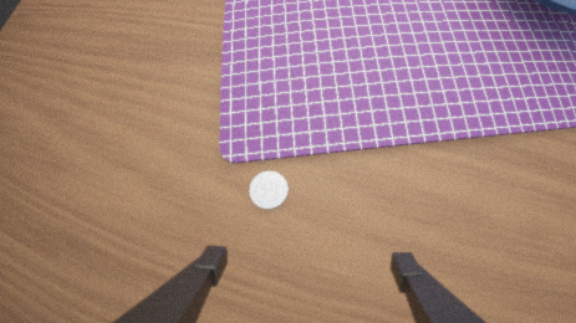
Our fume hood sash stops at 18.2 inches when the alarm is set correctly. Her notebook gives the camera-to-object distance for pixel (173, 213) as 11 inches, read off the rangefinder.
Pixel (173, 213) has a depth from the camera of 11 inches.
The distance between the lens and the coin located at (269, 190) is 10.8 inches.
